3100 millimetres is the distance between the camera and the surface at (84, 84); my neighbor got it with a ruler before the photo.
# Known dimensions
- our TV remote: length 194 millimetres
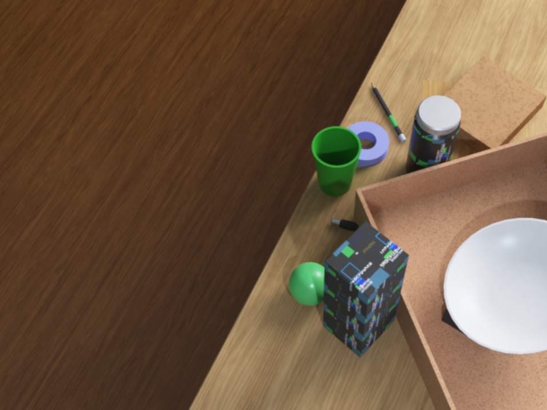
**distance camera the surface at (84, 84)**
3100 millimetres

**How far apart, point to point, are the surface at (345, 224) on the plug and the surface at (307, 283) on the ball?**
roughly 177 millimetres

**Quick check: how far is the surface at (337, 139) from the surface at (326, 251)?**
roughly 216 millimetres

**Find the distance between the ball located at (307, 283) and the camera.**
roughly 1441 millimetres

